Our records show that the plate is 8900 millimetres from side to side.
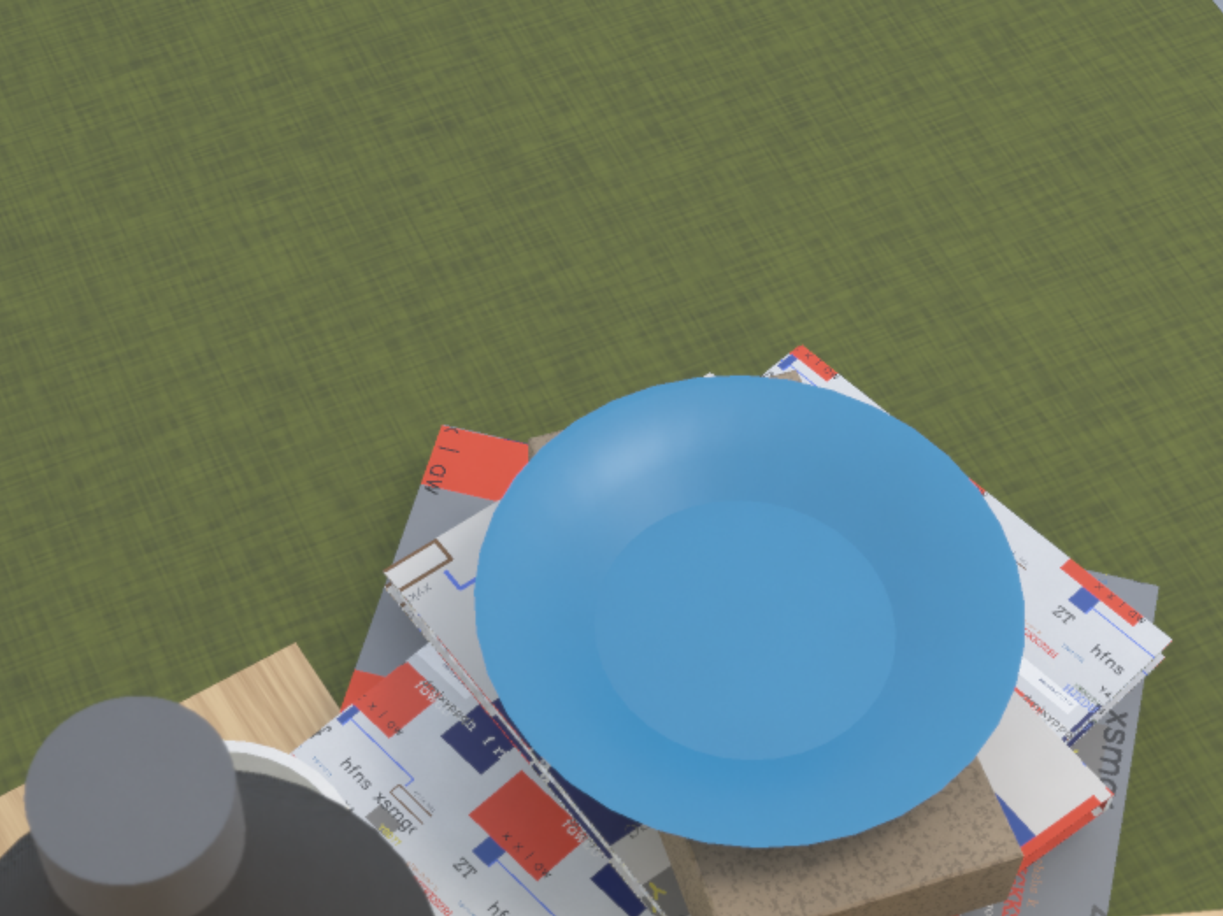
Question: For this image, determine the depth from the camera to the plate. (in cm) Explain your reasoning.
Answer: 8900 millimetres can't be right, so I'll go by the picture.
Physical size ≈ 14.0 cm
Opposite edges: (476, 611), (1023, 611)
Size in the image = 1023 - 476 = 547 px
Focal length ≈ 2500 px
Distance from the camera = focal length * physical size / size in the image = 2500 * 14.0 / 547 = 64.0 cm
